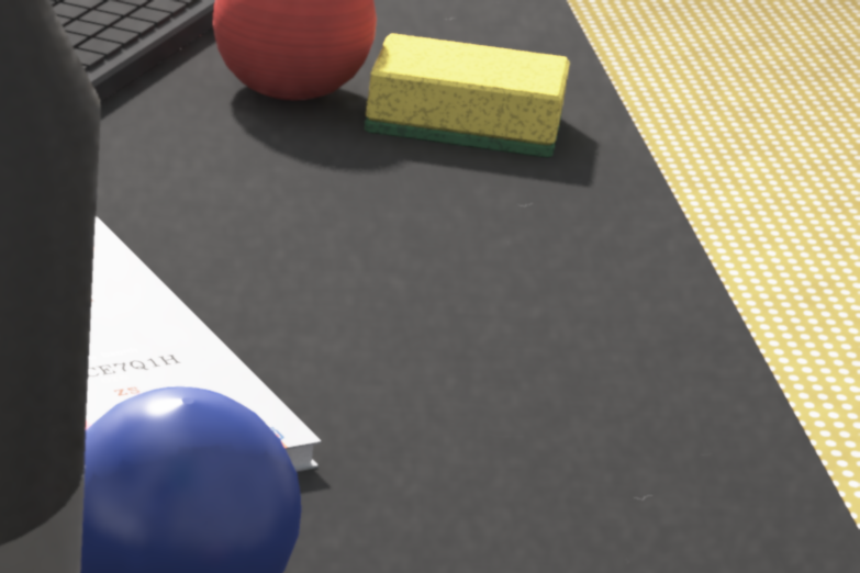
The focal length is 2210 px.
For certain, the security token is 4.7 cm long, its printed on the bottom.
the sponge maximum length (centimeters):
9
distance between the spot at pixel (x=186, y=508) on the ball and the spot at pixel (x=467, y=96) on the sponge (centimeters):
46.1
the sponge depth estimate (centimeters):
103.6
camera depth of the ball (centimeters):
63.7
